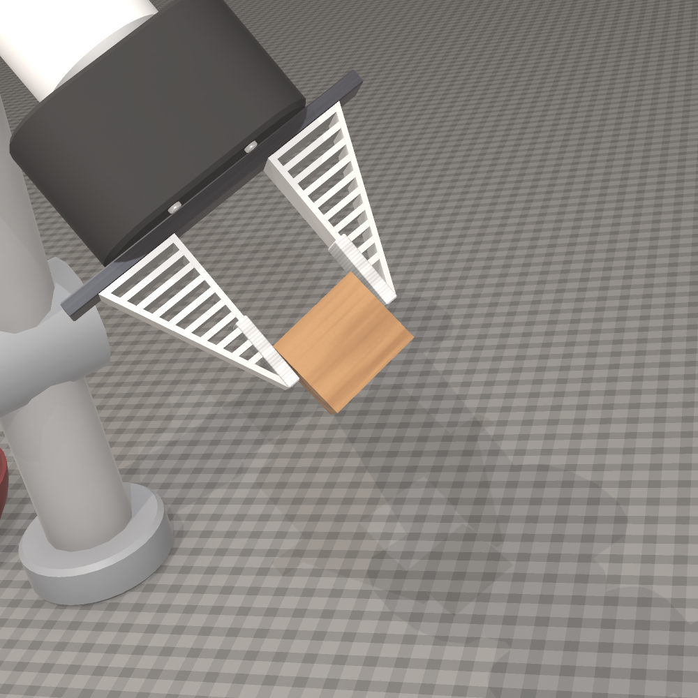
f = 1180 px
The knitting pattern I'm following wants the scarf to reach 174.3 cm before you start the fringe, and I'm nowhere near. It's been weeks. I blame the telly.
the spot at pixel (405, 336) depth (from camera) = 42.2 cm.
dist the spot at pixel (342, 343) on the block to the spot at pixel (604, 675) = 39.1 cm.
